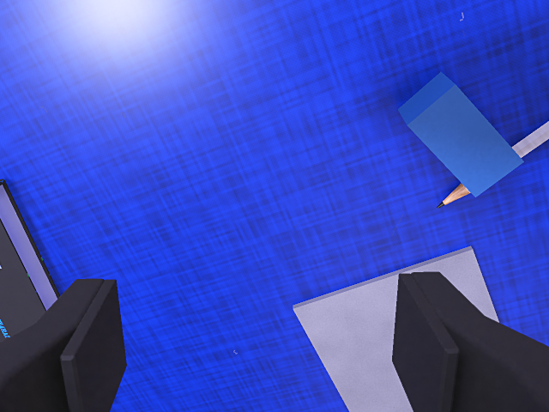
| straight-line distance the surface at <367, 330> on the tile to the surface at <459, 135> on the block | 13 centimetres |
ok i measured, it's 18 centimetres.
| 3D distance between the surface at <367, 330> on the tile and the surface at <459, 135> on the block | 18 centimetres |
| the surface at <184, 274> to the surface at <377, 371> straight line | 18 centimetres |
